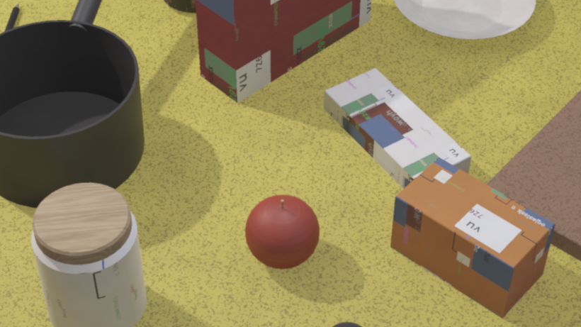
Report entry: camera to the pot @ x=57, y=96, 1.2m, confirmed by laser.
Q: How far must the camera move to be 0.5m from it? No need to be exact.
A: Going by the figure you gave, it's 0.7m.
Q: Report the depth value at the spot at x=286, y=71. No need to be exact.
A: It's 1.23m away.
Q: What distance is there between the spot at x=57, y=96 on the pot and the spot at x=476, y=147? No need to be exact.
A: I get 0.44m.
